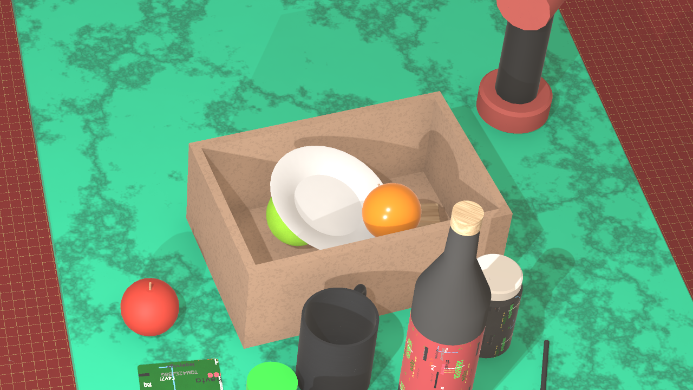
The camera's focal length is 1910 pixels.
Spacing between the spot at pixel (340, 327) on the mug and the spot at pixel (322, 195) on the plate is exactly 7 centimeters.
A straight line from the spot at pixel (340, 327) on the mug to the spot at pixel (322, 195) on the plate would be 7 centimeters long.
